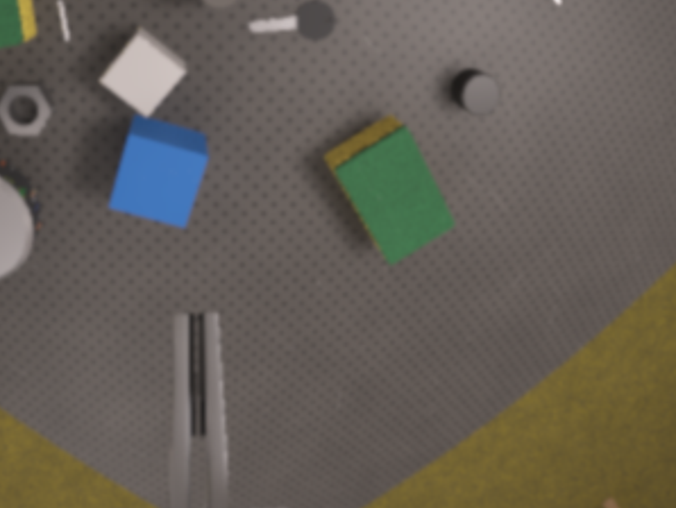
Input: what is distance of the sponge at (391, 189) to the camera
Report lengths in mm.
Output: 403 millimetres
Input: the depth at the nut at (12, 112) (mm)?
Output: 337 millimetres
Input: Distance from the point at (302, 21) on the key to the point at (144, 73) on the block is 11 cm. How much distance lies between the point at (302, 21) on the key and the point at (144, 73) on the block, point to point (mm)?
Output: 110 millimetres
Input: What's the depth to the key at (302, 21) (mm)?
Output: 370 millimetres
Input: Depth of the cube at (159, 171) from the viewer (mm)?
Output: 346 millimetres
